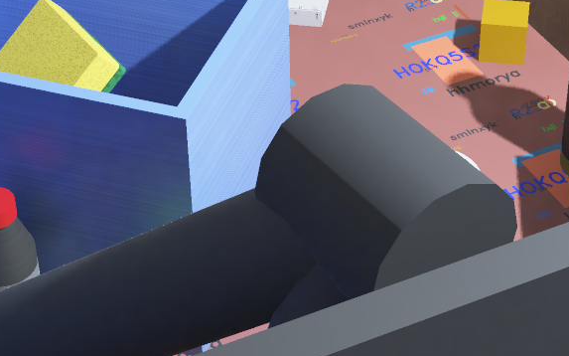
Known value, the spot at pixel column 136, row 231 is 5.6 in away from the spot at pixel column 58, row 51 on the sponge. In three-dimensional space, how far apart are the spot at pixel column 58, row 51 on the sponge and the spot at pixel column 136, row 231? 5.6 in.
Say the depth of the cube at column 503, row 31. Roughly 56.4 in.
